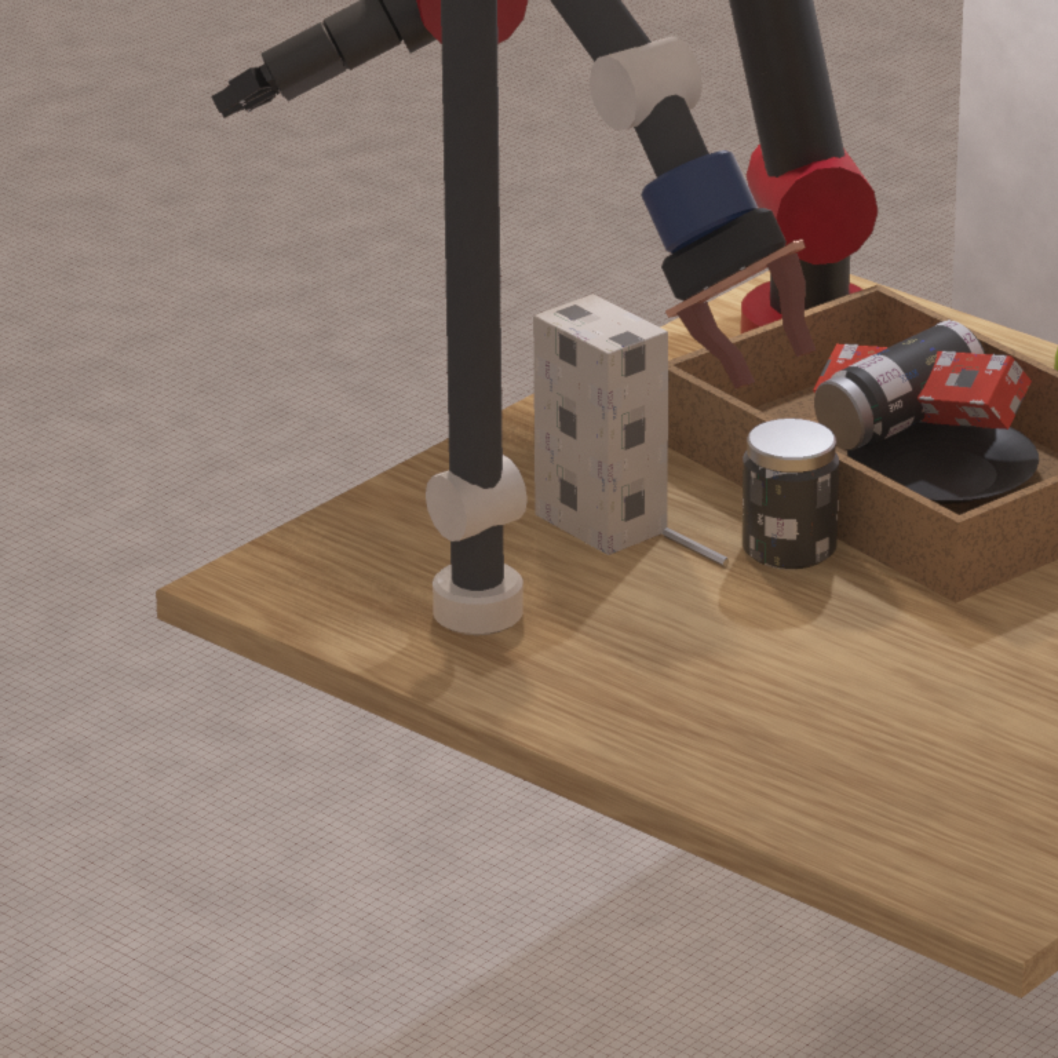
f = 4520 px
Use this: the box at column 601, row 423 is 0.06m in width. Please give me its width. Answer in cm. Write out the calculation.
True size ≈ 6.0 cm (as stated)
Answer: 6.0 cm
